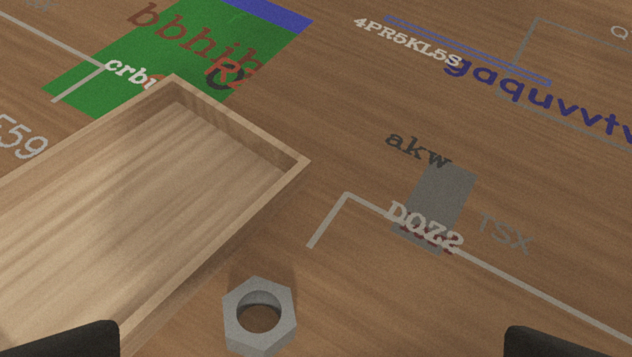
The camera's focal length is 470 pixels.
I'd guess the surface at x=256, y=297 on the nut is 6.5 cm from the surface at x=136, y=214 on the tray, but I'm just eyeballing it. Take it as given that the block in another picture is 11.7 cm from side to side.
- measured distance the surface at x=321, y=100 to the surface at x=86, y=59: 13.7 cm.
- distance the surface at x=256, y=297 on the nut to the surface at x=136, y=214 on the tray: 6.7 cm.
